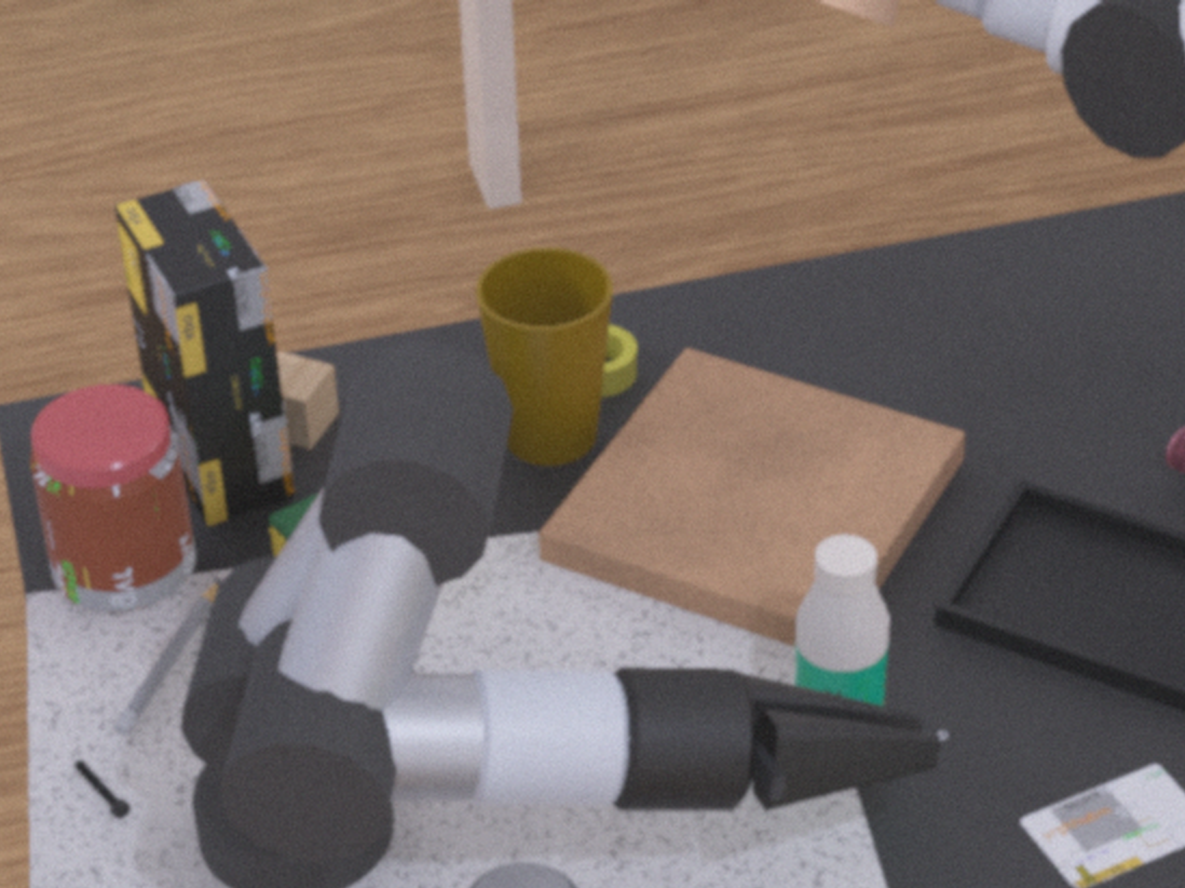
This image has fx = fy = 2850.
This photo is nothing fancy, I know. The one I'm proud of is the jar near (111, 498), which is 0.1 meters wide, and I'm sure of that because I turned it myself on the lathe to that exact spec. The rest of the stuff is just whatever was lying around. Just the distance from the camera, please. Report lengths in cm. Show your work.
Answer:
True size ≈ 10.0 cm, as given
Edges: (42, 512), (182, 484)
Apparent size = √((182 - 42)² + (512 - 484)²) = 143 px
Depth = focal length · true size / apparent size = 2850 · 10.0 / 143 = 199.3 cm
